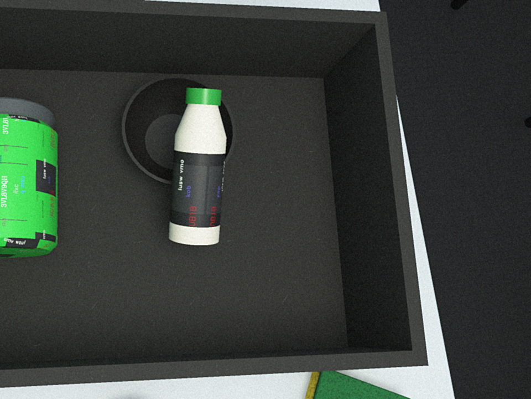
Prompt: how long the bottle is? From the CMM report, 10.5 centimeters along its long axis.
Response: 10.5 centimeters

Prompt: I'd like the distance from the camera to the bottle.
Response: 40.5 centimeters

